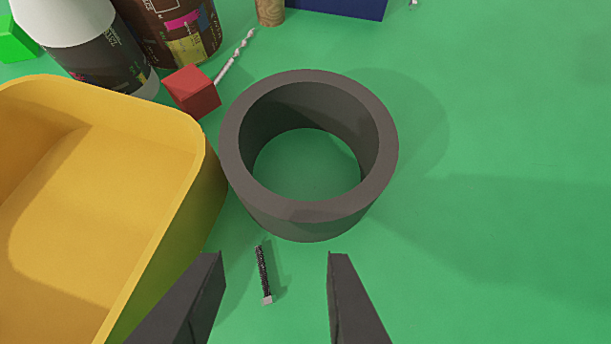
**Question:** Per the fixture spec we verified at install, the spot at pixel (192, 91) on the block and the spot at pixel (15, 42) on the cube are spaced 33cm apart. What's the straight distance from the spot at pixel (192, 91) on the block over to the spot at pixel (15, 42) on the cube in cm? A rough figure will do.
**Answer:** 33cm

